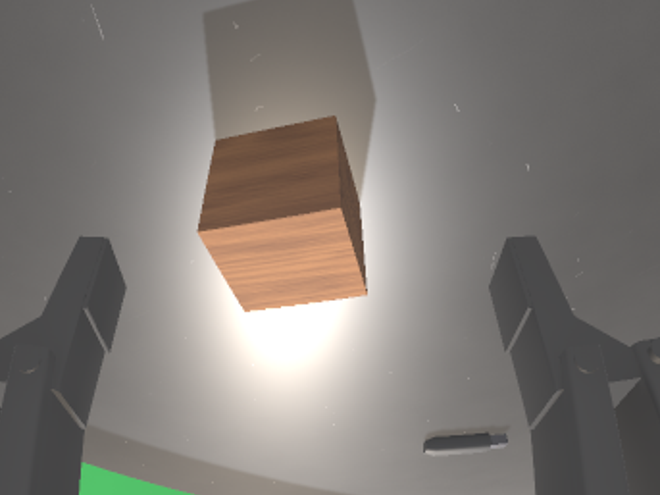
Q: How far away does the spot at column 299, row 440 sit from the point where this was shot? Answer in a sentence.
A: The spot at column 299, row 440 sits 334 mm from the camera.
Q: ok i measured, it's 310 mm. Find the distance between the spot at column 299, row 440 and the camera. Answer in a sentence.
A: The spot at column 299, row 440 sits 310 mm from the camera.
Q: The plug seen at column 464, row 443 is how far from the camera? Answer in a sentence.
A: The distance from the camera to the plug seen at column 464, row 443 is 307 mm.
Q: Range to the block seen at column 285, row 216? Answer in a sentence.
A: The distance from the camera to the block seen at column 285, row 216 is 121 mm.
